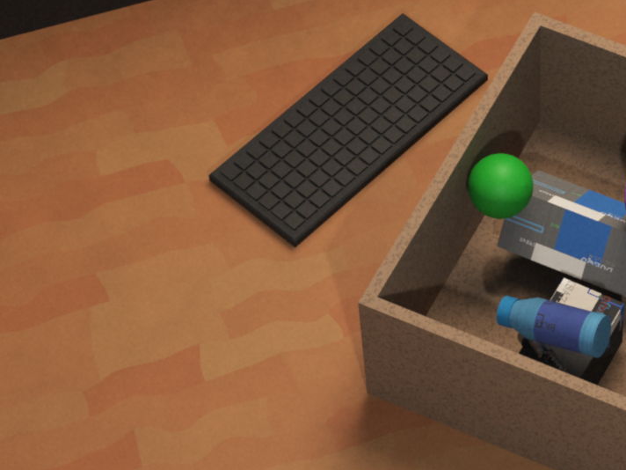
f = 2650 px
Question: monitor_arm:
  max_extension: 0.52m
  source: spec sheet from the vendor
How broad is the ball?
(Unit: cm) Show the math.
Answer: Depth ≈ 268.3 cm
Edge pixels: (471, 171), (528, 200)
Size in pixels = √((528 - 471)² + (200 - 171)²) = 64 px
Real size = depth × size in pixels / focal length = 268.3 × 64 / 2650 = 6.5 cm
